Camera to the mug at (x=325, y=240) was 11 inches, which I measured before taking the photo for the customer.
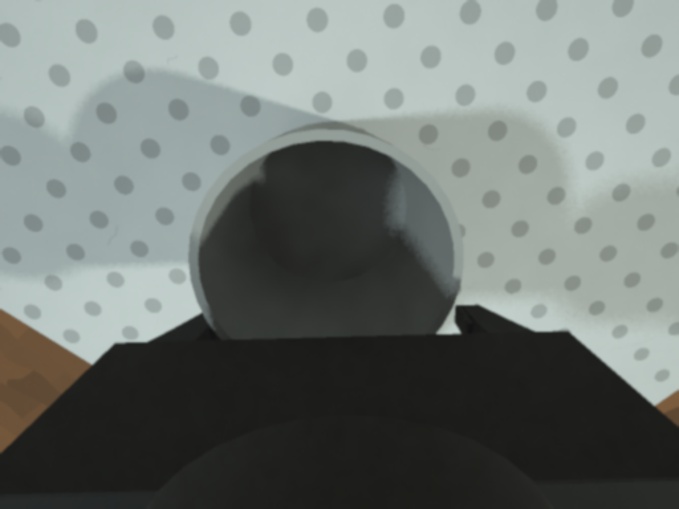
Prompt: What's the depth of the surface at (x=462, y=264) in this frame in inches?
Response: 6.6

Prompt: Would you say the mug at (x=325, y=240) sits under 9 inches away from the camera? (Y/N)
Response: N.

